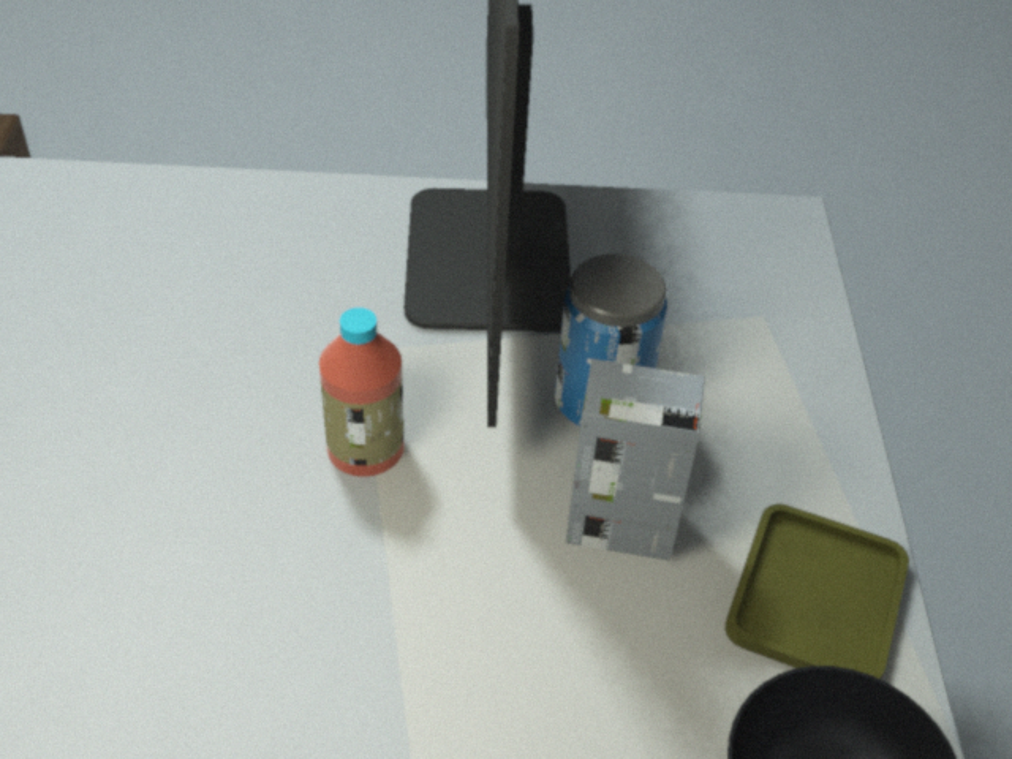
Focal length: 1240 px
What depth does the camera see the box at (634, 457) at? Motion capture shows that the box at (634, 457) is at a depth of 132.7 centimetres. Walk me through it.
Depth = 132.7 cm, as given
No estimate is needed, so the answer is 132.7 cm.
